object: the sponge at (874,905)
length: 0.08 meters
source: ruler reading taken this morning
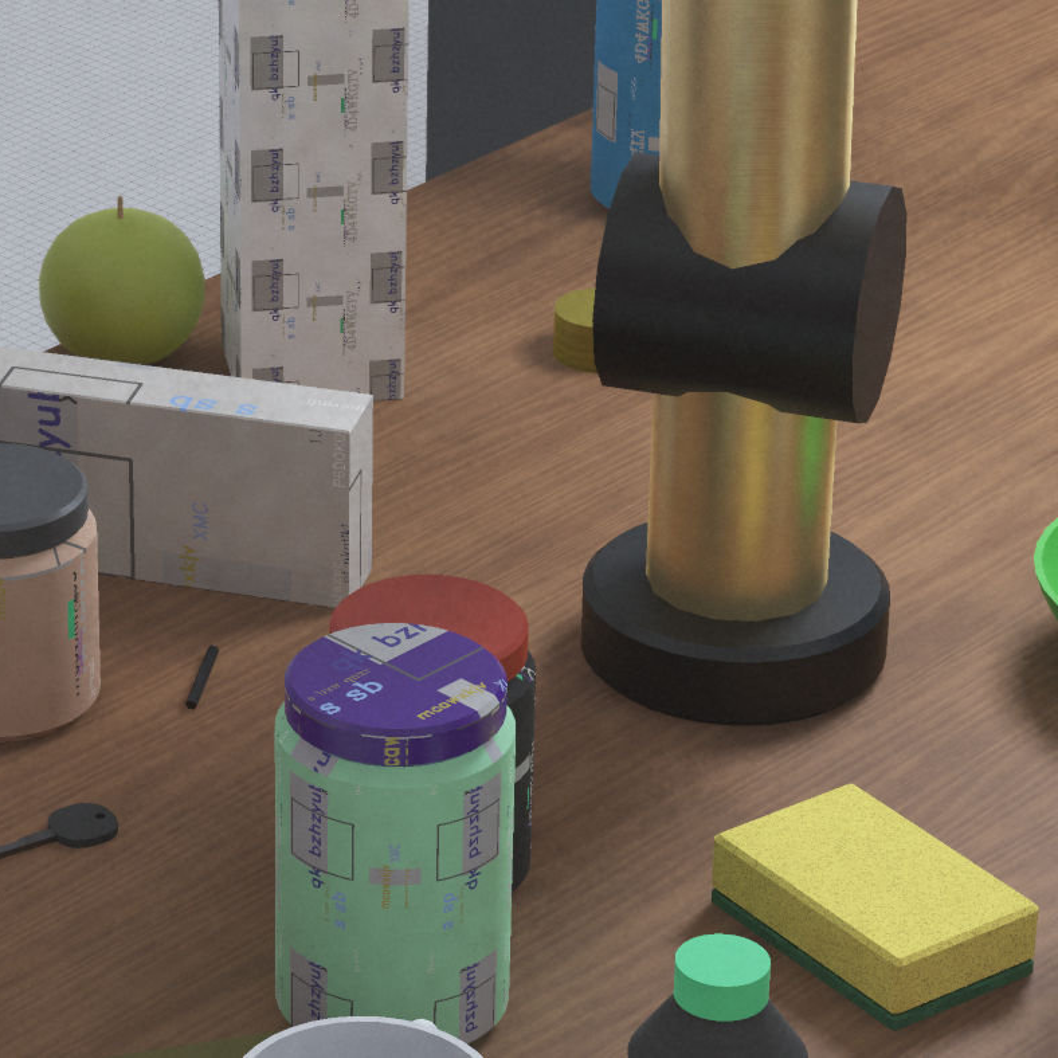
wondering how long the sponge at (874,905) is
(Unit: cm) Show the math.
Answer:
True size = 8.0 cm (given)
No estimate is needed, so the answer is 8.0 cm.
